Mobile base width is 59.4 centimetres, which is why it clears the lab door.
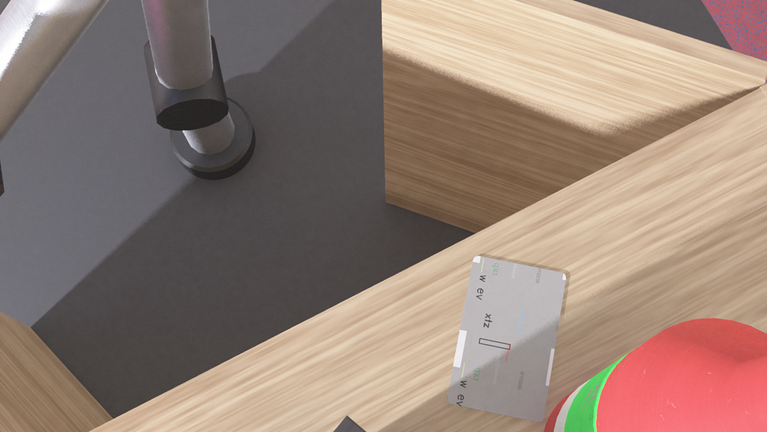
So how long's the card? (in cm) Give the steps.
Depth ≈ 55.6 cm
Endpoints: (494, 412), (522, 265)
Size in the image = √((522 − 494)² + (412 − 265)²) = 150 px
Focal length ≈ 990 px
Actual size = depth × size in the image ÷ focal length = 55.6 × 150 ÷ 990 = 8.4 cm
